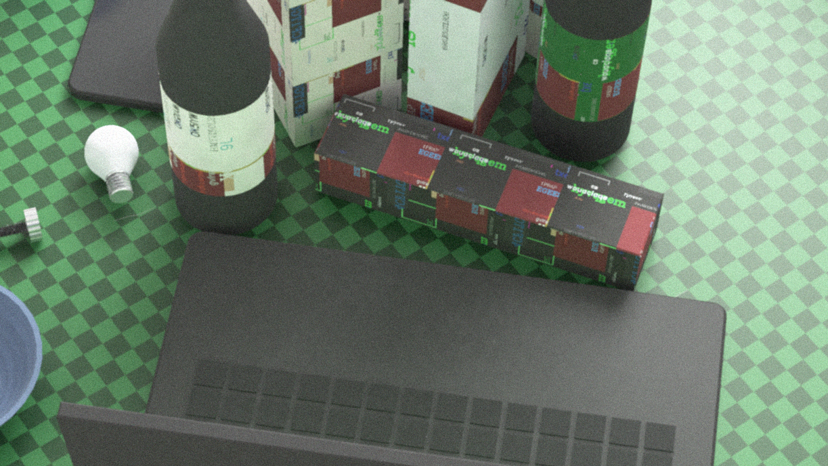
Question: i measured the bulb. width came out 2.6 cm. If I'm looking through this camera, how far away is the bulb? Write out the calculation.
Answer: Actual size ≈ 2.6 cm, as given
Edges: (87, 164), (135, 164)
Size in the image = 135 - 87 = 48 px
Focal length ≈ 2180 px
Distance = focal length × actual size / size in the image = 2180 × 2.6 / 48 = 118.1 cm
